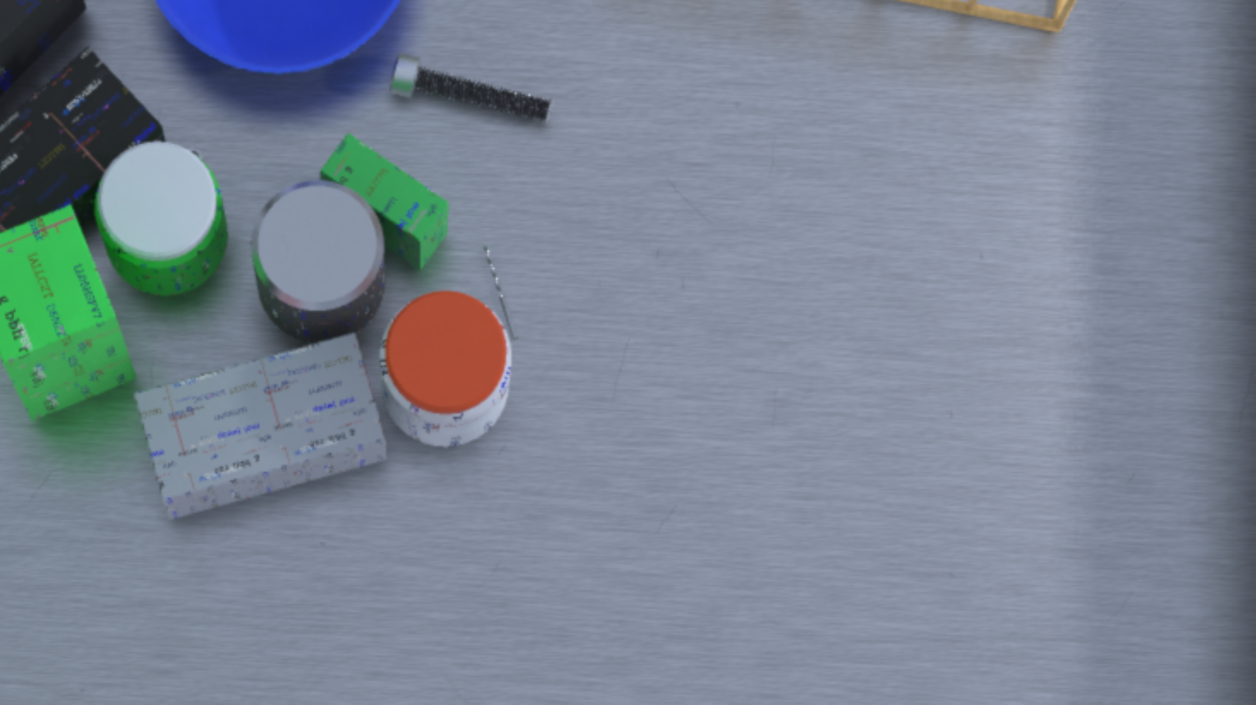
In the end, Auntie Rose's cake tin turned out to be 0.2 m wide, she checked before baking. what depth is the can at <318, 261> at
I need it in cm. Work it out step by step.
Physical size ≈ 7.2 cm
Edge pixels: (254, 272), (383, 249)
Apparent size = √((383 − 254)² + (272 − 249)²) = 131 px
Focal length ≈ 4610 px
Distance = focal length × physical size / apparent size = 4610 × 7.2 / 131 = 253.4 cm
